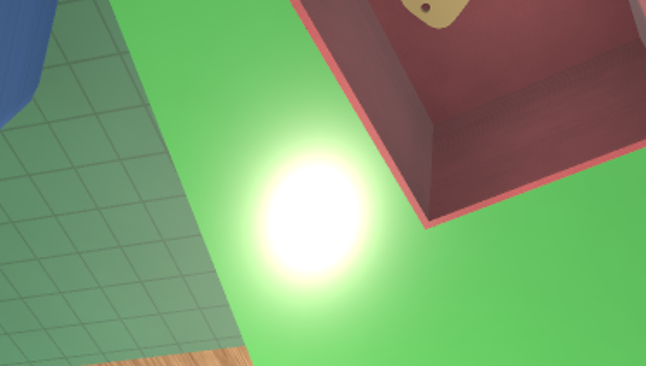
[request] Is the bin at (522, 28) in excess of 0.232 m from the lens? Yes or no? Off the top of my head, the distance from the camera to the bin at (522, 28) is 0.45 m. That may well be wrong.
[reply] Yes
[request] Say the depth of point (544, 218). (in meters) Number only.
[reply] 0.344
